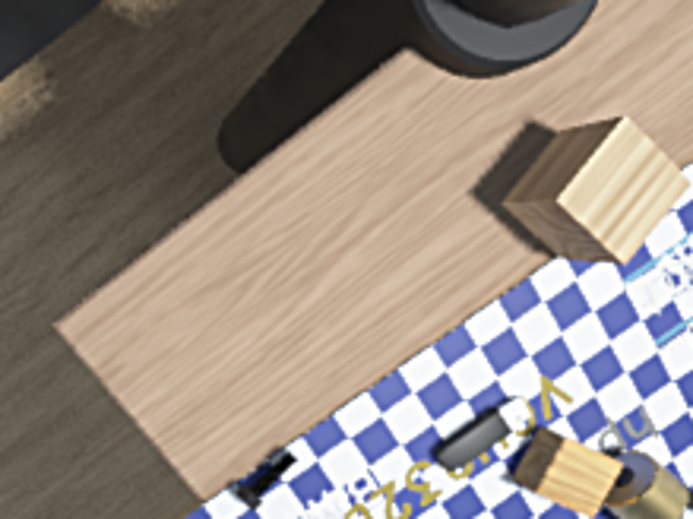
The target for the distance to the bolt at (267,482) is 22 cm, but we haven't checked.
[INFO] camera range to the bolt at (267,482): 30.5 cm
